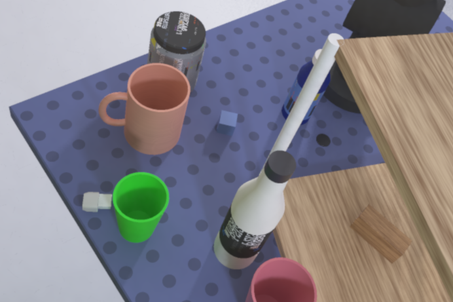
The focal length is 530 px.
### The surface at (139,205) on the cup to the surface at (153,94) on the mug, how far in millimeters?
171 mm

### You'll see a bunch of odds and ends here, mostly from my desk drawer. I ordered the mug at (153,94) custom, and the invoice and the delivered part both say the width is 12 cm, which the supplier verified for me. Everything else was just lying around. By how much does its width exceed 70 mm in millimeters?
50 mm

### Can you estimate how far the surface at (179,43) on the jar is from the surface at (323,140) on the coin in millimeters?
277 mm

